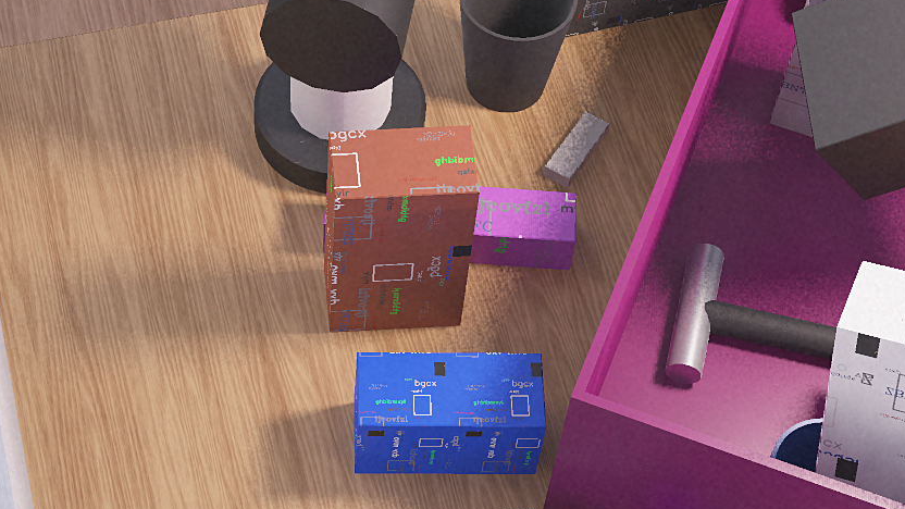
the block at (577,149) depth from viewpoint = 1.61m
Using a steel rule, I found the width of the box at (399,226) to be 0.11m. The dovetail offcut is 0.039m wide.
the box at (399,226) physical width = 0.11m
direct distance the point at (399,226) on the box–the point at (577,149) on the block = 0.27m
